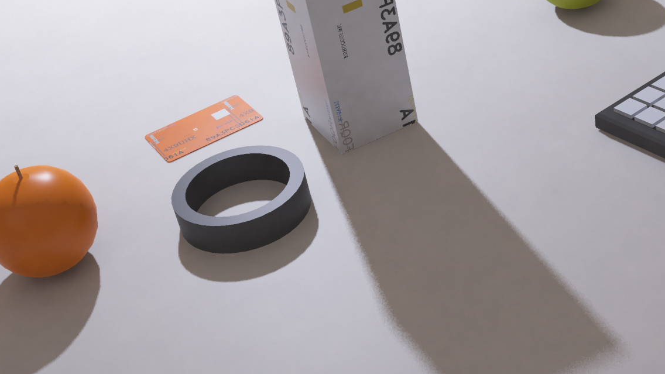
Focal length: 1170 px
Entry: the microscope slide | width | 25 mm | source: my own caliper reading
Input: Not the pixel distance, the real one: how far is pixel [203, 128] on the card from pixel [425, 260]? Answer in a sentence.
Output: It's about 271 mm.
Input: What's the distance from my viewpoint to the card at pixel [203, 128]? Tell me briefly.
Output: Roughly 947 mm.
